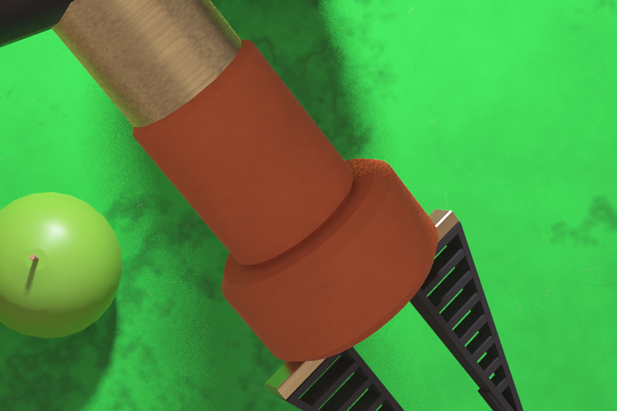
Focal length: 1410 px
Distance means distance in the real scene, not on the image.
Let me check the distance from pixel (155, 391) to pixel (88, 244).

My estimate is 3.6 in.

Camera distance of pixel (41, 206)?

Around 25.9 in.

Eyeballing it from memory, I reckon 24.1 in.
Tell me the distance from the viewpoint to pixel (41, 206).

Roughly 25.9 in from the viewpoint.

